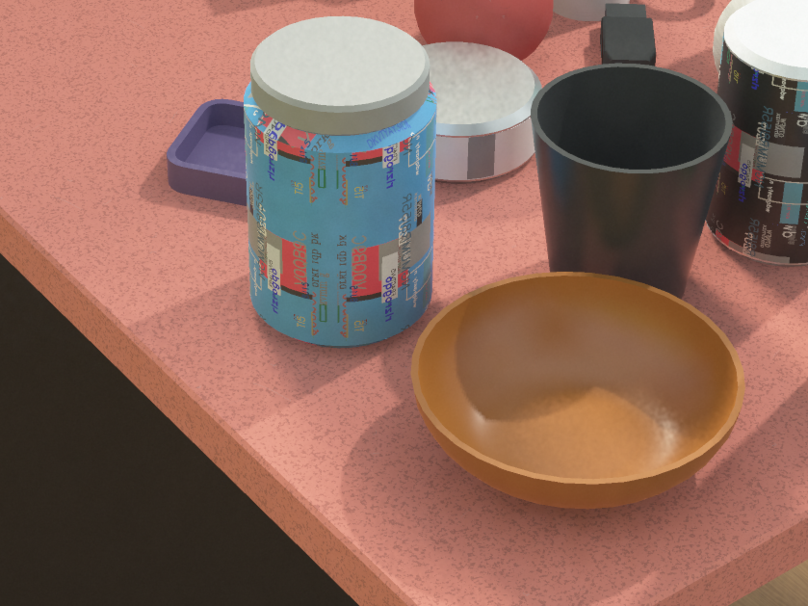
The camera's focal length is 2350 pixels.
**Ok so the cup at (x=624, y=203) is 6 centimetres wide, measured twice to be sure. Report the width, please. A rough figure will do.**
6 centimetres.

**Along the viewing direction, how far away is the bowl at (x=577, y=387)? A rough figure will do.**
77 centimetres.

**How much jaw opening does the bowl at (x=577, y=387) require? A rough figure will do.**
10 centimetres.

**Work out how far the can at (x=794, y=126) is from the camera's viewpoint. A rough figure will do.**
79 centimetres.

